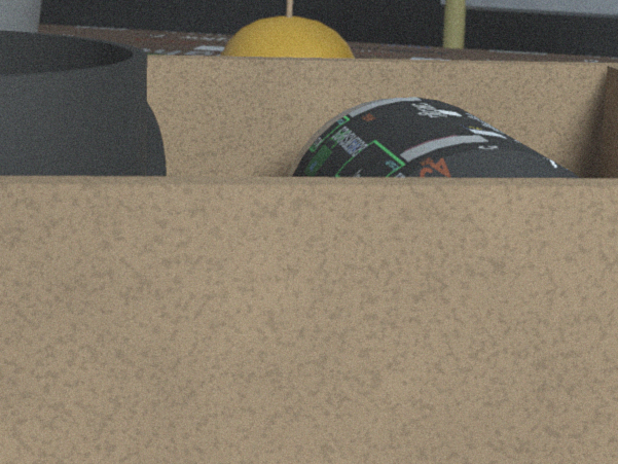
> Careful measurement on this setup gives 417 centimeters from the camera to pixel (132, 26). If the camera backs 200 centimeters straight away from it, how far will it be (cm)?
617 centimeters
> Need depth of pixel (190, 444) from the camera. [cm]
around 34 centimeters
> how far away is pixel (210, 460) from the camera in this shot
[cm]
around 34 centimeters
